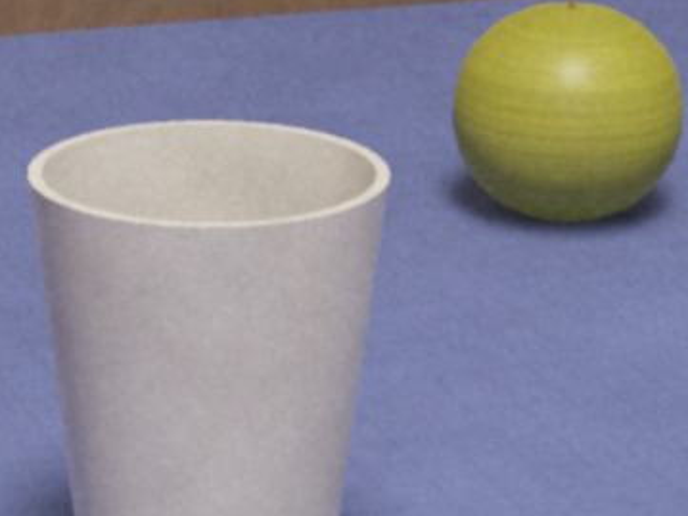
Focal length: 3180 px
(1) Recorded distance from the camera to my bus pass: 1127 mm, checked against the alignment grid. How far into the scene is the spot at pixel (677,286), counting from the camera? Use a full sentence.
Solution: Relative to the camera, the spot at pixel (677,286) sits at a depth of 1052 mm.
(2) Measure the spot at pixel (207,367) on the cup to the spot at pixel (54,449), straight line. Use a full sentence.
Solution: Taking depth into account, the spot at pixel (207,367) on the cup and the spot at pixel (54,449) are 166 mm apart.
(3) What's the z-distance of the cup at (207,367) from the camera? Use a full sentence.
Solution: The depth at the cup at (207,367) is 750 mm.
